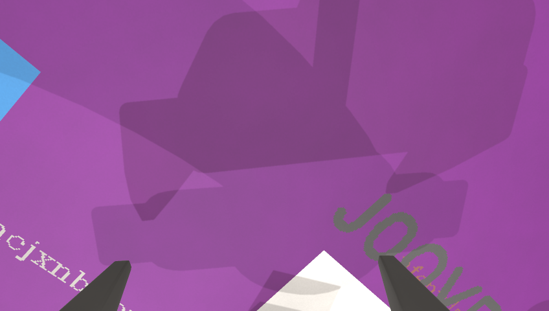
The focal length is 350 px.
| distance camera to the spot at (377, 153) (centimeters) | 16.5 |
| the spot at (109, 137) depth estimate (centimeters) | 15.2 |
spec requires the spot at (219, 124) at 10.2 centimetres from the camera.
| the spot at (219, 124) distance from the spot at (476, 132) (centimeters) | 12.1 |
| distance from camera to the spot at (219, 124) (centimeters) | 15.5 |
